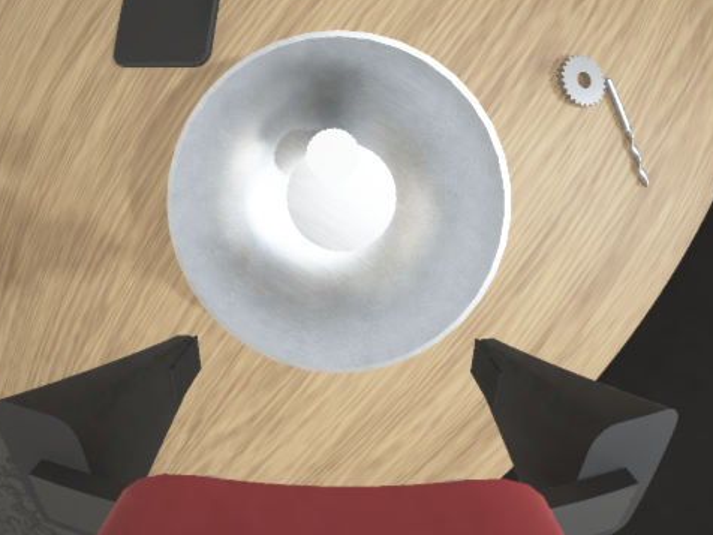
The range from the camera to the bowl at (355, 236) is 10 inches.
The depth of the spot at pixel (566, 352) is 11 inches.
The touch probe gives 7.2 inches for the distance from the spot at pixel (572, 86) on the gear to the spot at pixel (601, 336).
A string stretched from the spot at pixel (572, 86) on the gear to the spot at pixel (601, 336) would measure 7.2 inches.
